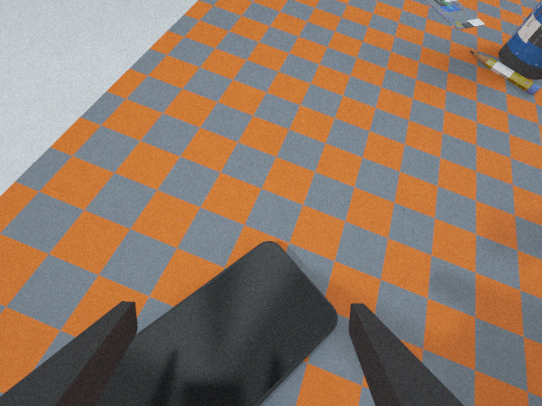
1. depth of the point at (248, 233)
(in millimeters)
roughly 226 mm
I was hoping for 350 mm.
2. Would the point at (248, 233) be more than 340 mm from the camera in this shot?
no
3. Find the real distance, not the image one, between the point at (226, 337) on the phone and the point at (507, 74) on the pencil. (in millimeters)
roughly 419 mm
